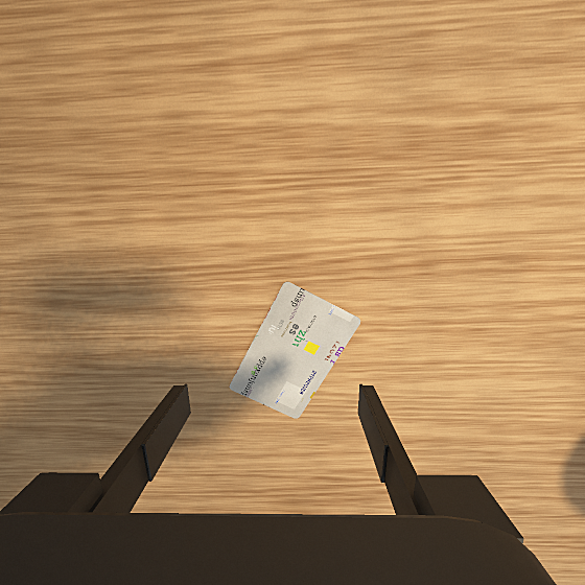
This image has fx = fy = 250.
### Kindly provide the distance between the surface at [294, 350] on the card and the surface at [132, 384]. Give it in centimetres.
Around 11.6cm

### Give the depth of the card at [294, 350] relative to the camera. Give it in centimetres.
Around 16.1cm

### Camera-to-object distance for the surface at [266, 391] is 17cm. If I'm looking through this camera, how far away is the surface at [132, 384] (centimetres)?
Around 17.2cm

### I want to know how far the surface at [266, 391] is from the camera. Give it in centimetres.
17cm

